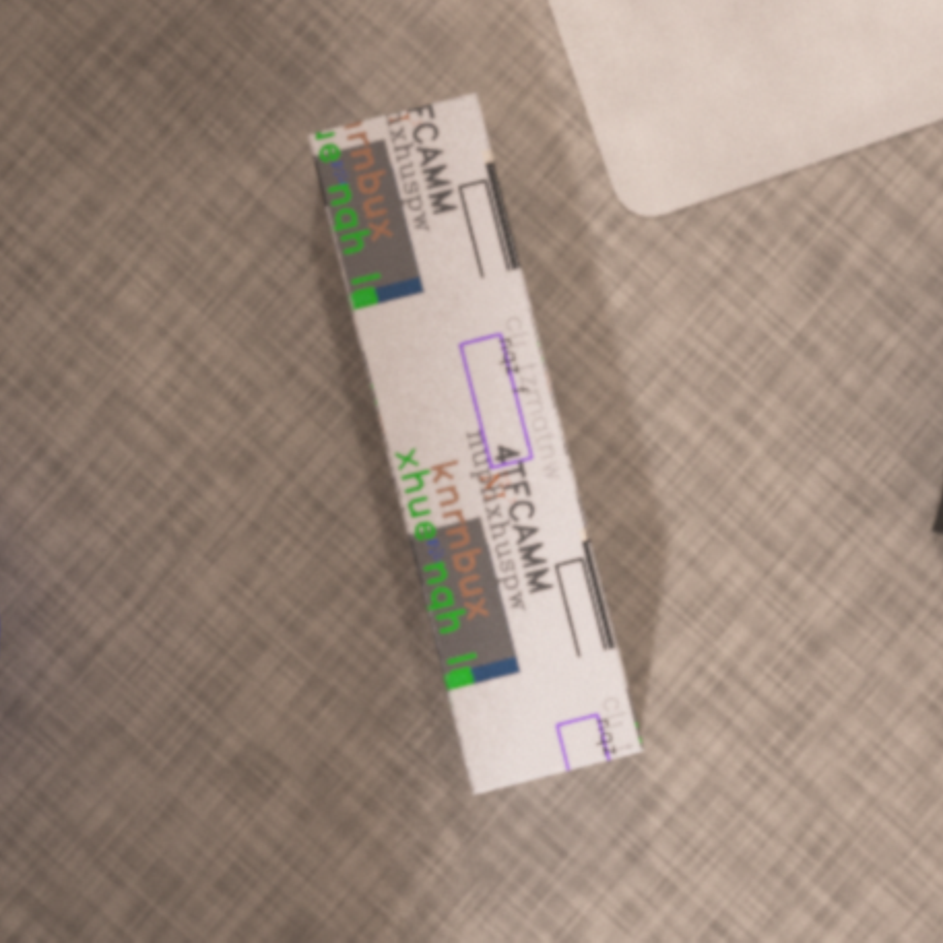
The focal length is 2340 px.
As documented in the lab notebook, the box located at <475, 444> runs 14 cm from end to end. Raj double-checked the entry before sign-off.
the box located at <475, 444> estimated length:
14 cm.
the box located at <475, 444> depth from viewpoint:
48.4 cm.
